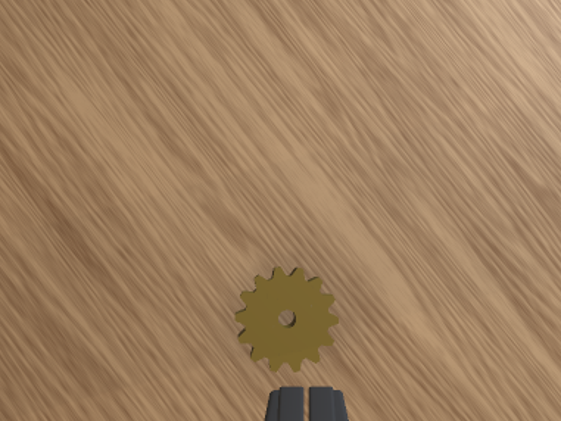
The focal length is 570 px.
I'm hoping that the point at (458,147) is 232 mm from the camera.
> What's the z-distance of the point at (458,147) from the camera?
257 mm.
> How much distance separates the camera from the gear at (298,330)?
233 mm.
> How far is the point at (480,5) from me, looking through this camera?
265 mm.
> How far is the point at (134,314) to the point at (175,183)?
58 mm.
